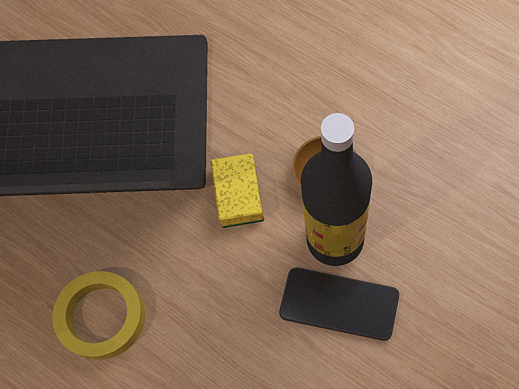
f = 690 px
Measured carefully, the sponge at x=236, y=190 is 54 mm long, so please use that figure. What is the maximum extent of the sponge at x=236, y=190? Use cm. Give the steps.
True size = 5.4 cm (given)
There's nothing to calculate: the length is 5.4 cm.
